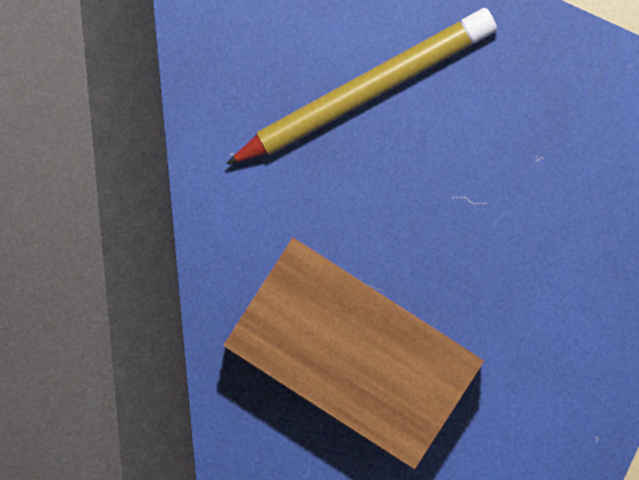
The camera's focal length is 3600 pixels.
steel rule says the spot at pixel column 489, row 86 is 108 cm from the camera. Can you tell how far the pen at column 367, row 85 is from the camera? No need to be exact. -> Approx. 107 cm.
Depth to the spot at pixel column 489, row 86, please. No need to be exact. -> 108 cm.
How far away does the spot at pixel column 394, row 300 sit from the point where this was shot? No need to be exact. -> Approx. 108 cm.
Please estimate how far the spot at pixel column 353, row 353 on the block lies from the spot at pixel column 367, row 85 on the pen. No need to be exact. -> Approx. 8 cm.
